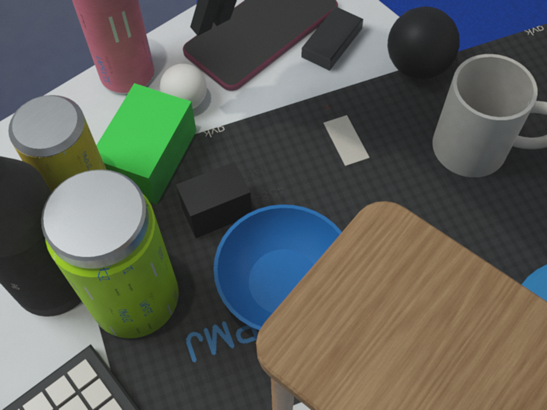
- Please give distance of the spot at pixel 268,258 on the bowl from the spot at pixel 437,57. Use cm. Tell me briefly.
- Roughly 23.6cm in a straight line.
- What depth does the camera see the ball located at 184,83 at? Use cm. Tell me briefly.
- Maybe 62.4cm.
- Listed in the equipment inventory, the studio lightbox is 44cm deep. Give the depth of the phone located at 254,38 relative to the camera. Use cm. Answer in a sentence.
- The camera is 69cm from the phone located at 254,38.
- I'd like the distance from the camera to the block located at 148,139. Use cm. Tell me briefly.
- Maybe 58.9cm.
